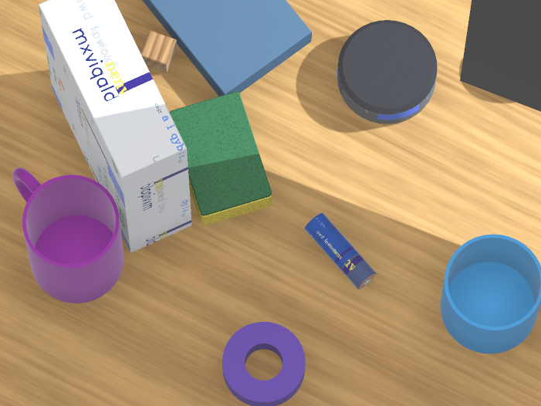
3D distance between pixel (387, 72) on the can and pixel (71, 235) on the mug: 0.3 m
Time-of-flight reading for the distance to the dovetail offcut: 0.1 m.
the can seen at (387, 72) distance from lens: 3.33 m
